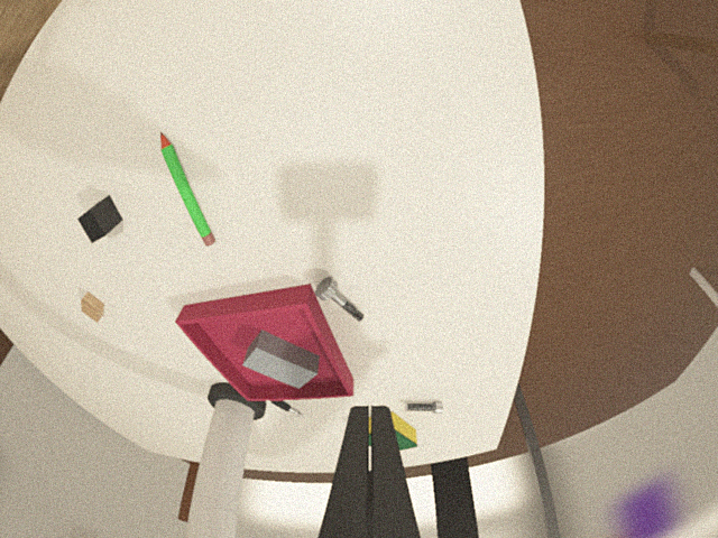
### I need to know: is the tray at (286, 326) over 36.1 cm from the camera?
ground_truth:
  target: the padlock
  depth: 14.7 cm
No

